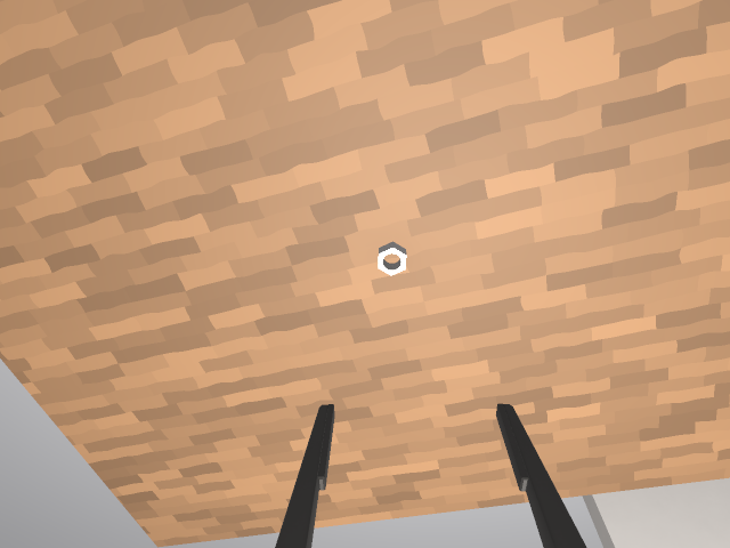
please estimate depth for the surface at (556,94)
~344 mm

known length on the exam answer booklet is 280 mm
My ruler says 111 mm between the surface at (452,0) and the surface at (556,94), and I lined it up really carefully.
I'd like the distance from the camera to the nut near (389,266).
~433 mm

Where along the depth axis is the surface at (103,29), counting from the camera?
~354 mm

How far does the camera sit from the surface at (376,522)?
~1837 mm

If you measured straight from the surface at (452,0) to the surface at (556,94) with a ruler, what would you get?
111 mm

